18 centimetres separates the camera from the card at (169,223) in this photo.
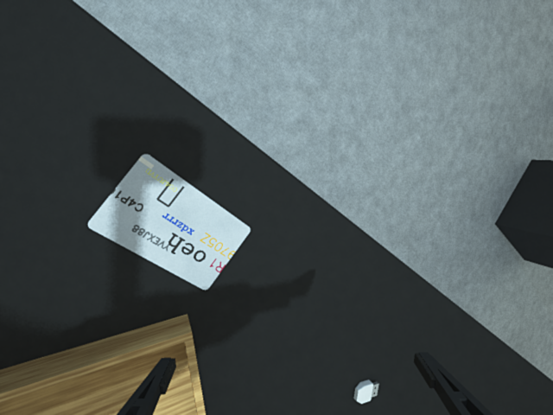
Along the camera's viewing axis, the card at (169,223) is 18 centimetres out.
